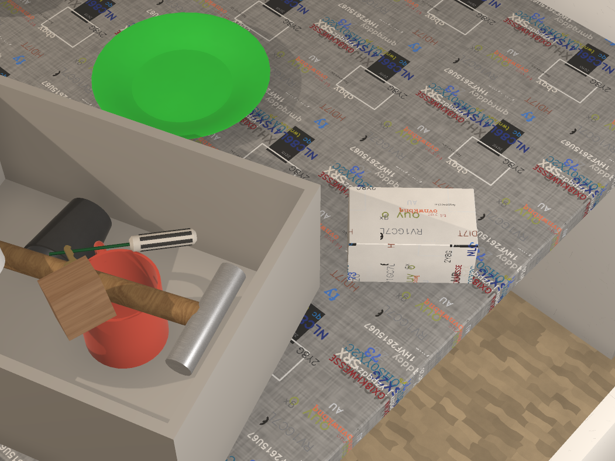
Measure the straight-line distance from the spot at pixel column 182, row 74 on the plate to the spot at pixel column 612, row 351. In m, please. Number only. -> 0.862
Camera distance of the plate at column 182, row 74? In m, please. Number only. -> 1.51
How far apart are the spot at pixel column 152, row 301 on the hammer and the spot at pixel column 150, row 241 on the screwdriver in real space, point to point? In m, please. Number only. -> 0.097
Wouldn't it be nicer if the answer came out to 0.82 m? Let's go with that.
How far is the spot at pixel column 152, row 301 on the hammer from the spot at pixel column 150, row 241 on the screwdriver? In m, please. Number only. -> 0.097
